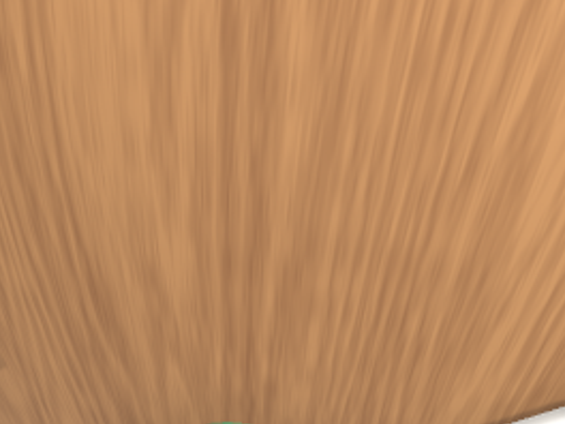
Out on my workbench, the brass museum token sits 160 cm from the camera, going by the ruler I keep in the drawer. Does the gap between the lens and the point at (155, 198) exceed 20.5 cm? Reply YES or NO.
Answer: YES
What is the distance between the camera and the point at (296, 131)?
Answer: 21.1 cm
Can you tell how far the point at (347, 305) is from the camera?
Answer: 25.7 cm
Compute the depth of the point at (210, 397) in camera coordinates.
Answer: 32 cm
